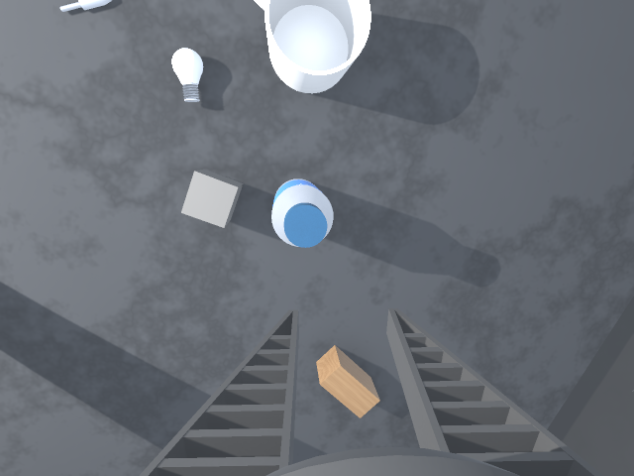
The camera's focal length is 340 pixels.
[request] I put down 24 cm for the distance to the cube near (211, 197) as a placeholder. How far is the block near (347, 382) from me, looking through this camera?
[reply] 36.3 cm
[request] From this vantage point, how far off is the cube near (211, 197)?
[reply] 30.5 cm
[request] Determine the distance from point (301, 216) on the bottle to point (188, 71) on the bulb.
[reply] 17.4 cm
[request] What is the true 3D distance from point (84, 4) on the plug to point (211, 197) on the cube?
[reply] 19.2 cm
